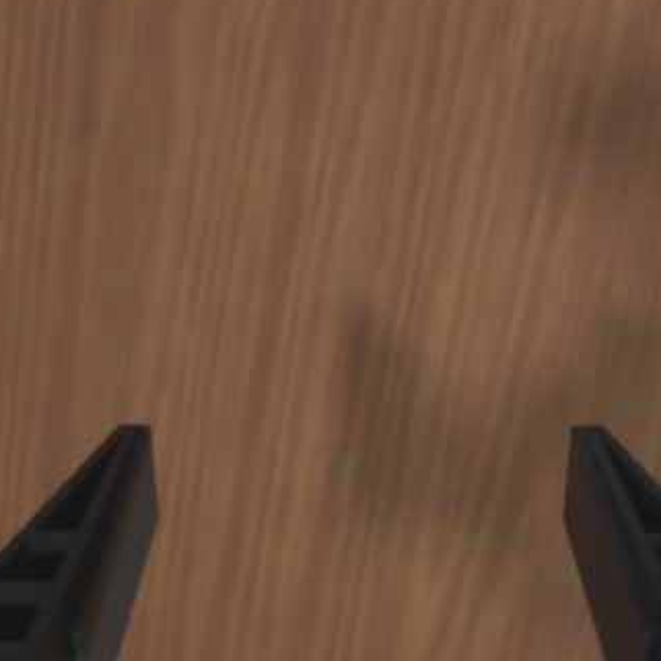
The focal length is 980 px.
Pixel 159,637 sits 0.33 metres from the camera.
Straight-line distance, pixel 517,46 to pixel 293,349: 0.107 metres.
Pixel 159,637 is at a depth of 0.33 metres.
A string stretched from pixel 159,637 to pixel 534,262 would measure 0.175 metres.
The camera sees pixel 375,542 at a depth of 0.296 metres.
